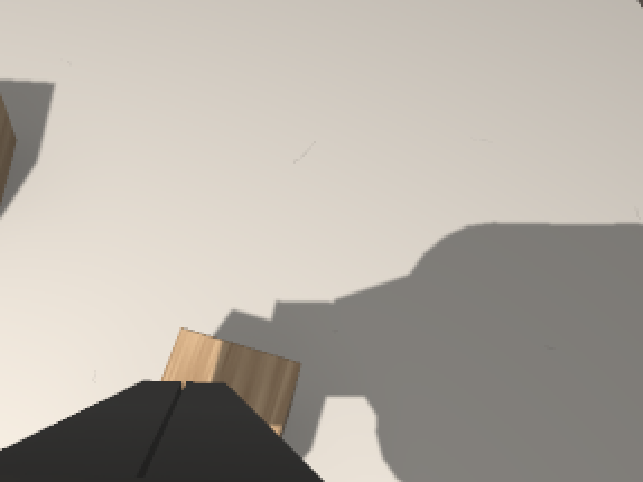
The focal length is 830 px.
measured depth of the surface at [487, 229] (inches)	11.6
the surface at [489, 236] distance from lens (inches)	11.5
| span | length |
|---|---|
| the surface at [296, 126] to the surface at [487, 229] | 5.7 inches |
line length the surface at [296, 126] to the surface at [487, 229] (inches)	5.7
